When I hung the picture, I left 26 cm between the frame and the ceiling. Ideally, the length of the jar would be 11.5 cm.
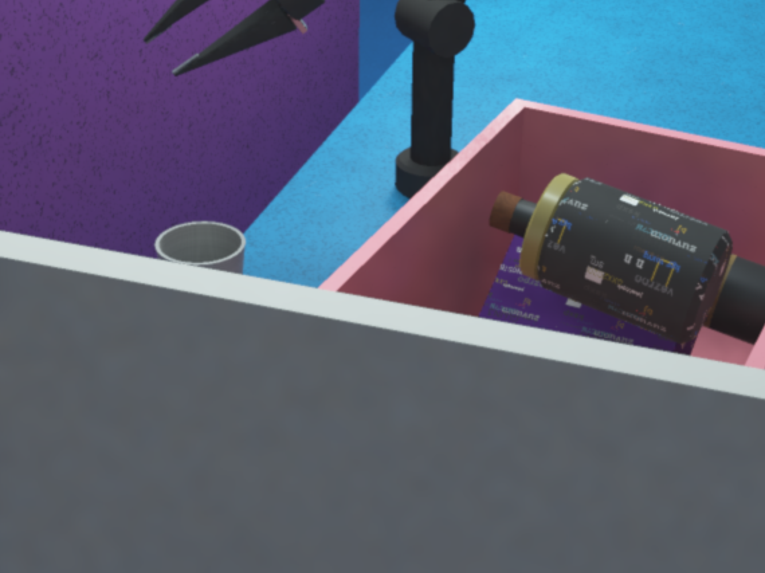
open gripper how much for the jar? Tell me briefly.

Close to 8.7 cm.

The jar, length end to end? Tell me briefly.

I'd say 14.5 cm.

